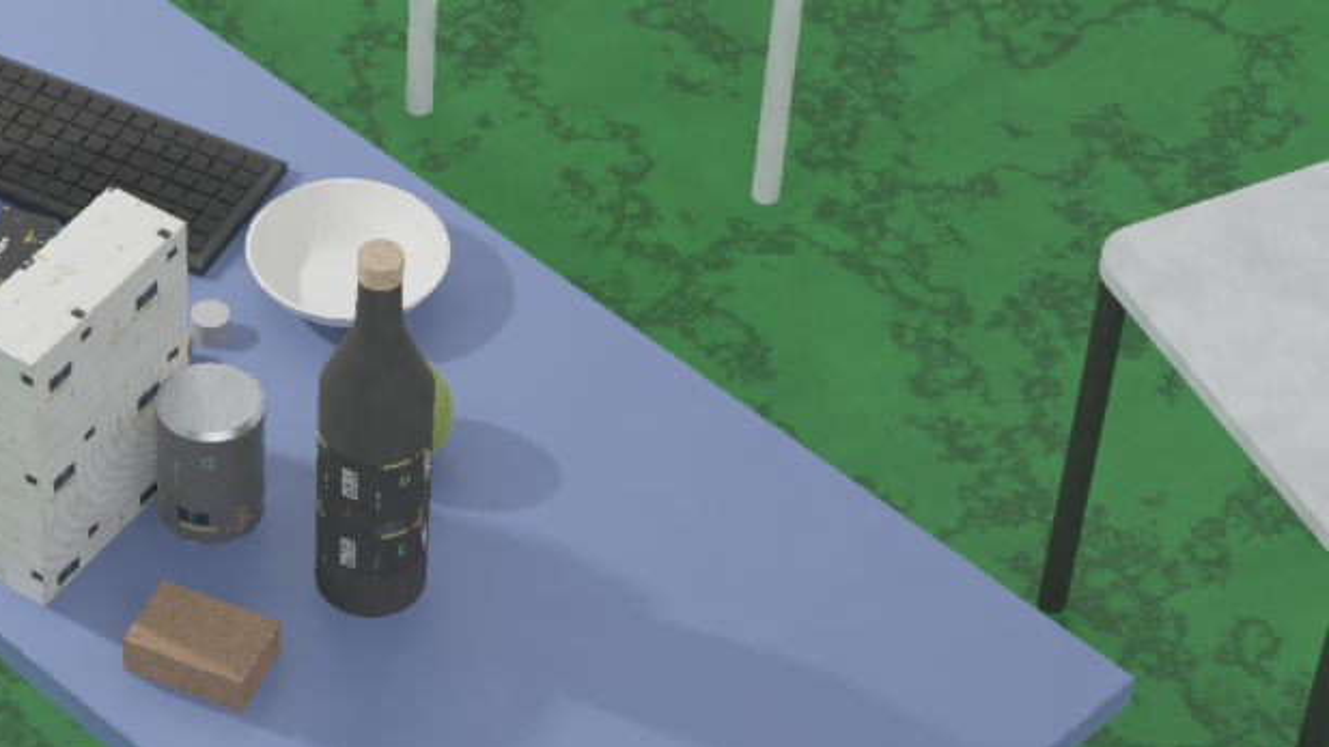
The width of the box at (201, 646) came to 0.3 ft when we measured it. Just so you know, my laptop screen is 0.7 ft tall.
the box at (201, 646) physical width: 0.3 ft
